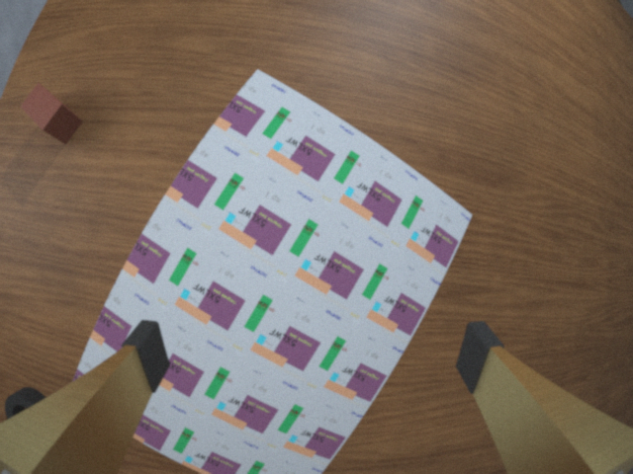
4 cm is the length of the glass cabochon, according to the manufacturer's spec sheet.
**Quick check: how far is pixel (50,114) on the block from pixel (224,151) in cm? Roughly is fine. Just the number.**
13

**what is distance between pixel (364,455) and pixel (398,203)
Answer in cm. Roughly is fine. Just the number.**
21

